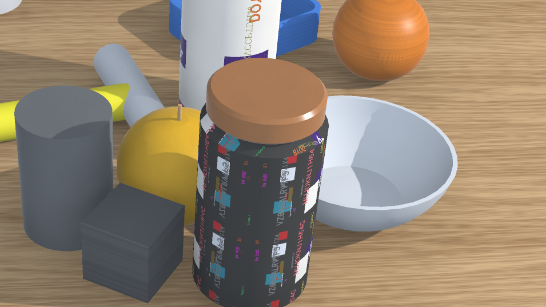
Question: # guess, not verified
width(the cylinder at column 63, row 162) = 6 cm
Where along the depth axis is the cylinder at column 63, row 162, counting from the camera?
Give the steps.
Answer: Actual size: about 5.3 cm
Endpoints: (19, 168), (113, 167)
Size in pixels = sqrt((113 - 19)^2 + (168 - 167)^2) = 94 px
Focal length: about 1060 px
Distance from the camera = focal length * actual size / size in pixels = 1060 * 5.3 / 94 = 59.8 cm
